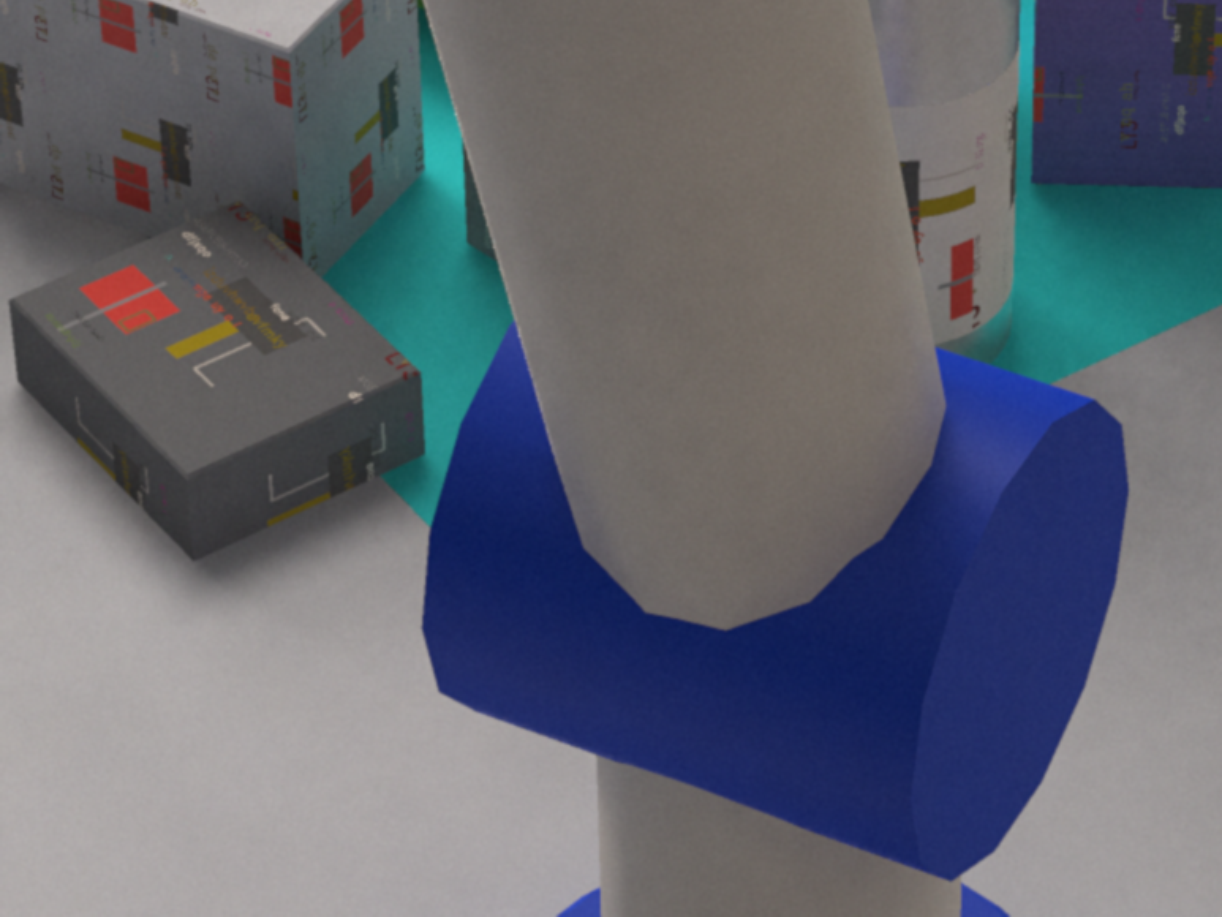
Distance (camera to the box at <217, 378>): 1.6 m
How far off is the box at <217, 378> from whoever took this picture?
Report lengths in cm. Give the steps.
Distance from the camera = 160.0 cm (from the question)
So the depth is 160.0 cm.
